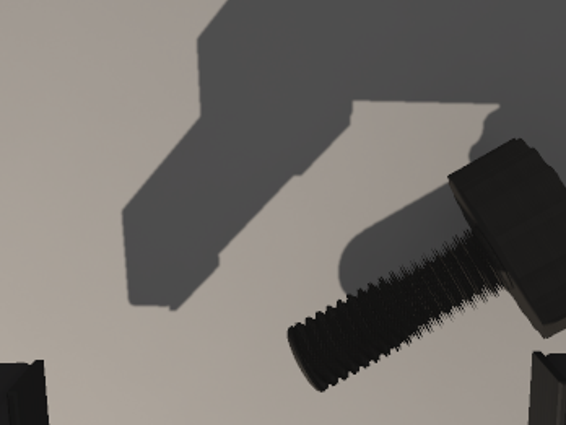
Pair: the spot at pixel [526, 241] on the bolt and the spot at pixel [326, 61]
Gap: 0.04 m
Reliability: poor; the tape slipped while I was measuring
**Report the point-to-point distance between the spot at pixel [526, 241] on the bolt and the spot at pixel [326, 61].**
0.06 m.

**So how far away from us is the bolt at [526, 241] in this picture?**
0.12 m.

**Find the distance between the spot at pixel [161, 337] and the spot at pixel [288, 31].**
0.079 m.

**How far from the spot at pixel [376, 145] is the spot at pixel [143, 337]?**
0.073 m.

